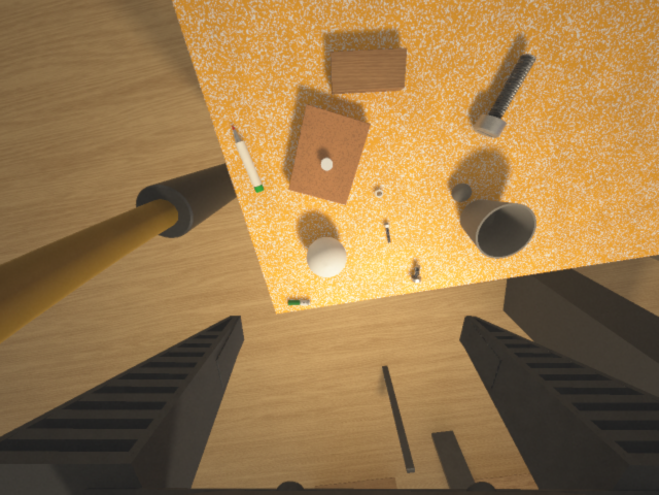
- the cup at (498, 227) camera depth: 42.5 centimetres
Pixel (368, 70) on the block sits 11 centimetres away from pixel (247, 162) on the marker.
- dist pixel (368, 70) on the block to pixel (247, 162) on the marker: 11 centimetres
